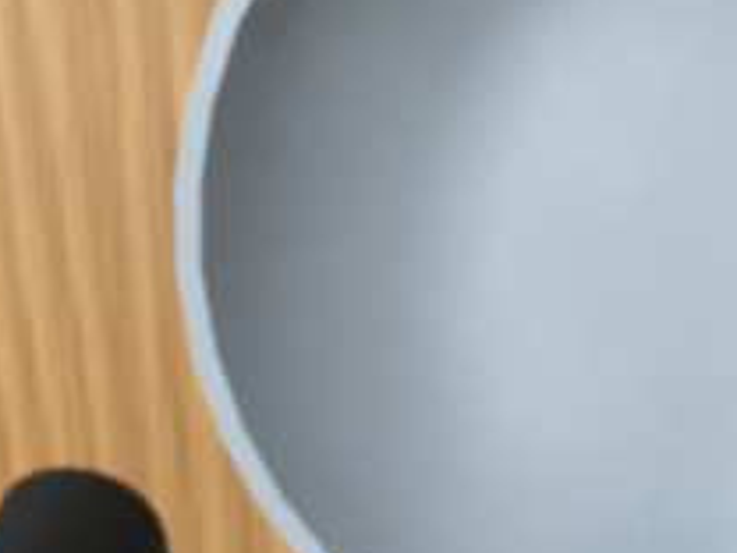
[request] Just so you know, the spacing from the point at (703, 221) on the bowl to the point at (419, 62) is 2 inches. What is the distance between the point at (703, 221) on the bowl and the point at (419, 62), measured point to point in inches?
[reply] 2 inches
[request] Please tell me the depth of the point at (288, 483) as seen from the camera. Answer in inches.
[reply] around 7.5 inches
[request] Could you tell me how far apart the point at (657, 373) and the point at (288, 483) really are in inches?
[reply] around 2.4 inches
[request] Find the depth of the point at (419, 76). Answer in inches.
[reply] around 8.1 inches
